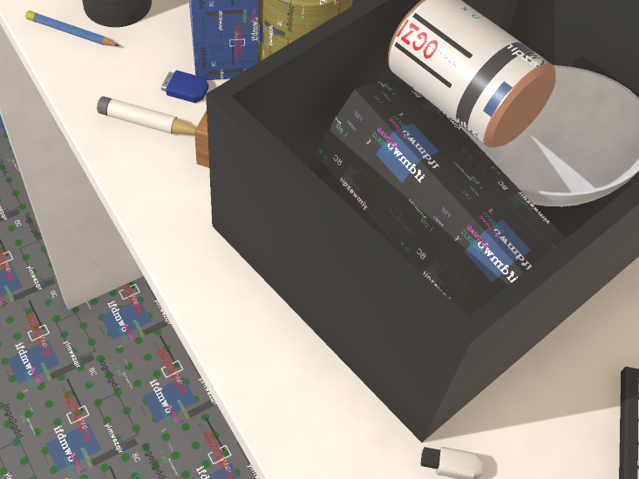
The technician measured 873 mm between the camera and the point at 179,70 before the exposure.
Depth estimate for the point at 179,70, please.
873 mm

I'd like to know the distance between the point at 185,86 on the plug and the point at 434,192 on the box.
Approx. 301 mm

